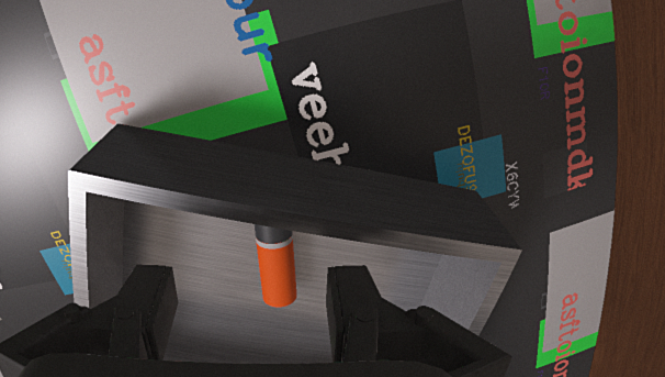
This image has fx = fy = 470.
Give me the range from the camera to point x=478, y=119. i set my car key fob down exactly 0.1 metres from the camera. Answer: Along the camera's viewing axis, point x=478, y=119 is 0.177 metres out.
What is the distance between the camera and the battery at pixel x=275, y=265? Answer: The camera is separated from the battery at pixel x=275, y=265 by 0.177 metres.
